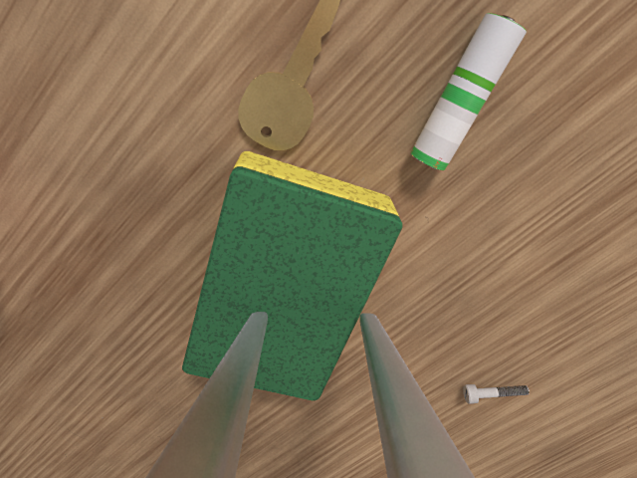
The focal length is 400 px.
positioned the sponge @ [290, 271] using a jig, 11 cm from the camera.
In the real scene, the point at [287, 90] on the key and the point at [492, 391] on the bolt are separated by 13 cm, point to point.
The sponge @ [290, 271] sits 11 cm from the camera.
